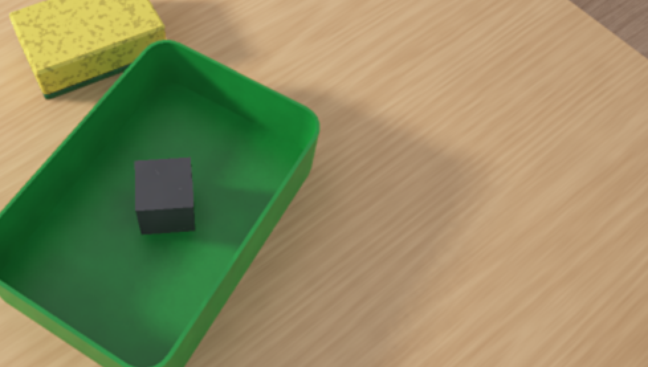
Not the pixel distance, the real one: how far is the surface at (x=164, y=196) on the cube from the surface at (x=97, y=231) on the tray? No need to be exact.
The Euclidean distance from the surface at (x=164, y=196) on the cube to the surface at (x=97, y=231) on the tray measures 6 cm.
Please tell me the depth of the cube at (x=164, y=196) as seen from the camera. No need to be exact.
The depth of the cube at (x=164, y=196) is 40 cm.
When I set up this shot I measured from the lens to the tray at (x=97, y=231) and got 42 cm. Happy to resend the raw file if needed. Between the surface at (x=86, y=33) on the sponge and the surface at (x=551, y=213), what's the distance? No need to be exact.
The 3D distance between the surface at (x=86, y=33) on the sponge and the surface at (x=551, y=213) comes to 33 cm.
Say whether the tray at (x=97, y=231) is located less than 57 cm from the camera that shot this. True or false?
True.
